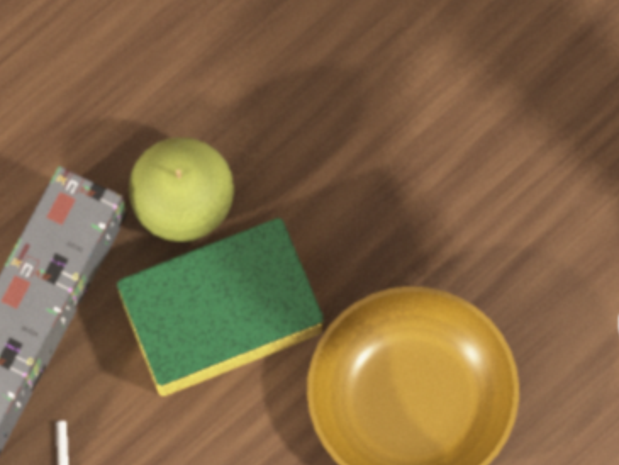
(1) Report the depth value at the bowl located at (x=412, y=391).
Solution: 5.2 feet.
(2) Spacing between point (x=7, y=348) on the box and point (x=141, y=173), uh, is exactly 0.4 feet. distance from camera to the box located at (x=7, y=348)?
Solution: 4.9 feet.
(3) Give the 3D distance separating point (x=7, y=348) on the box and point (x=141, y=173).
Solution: 0.4 feet.
